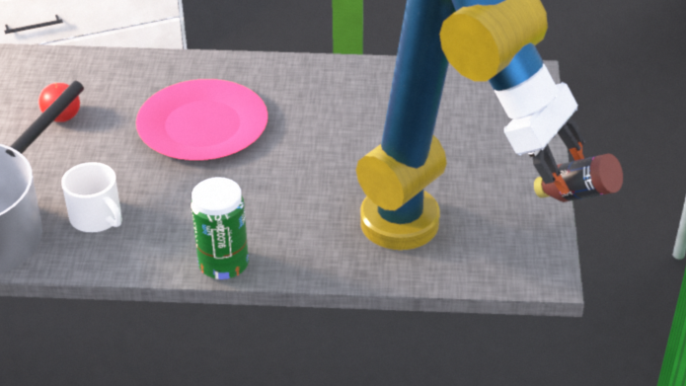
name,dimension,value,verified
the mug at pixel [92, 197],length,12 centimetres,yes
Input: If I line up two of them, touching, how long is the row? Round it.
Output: 24 centimetres
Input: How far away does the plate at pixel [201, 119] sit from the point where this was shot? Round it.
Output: 242 centimetres
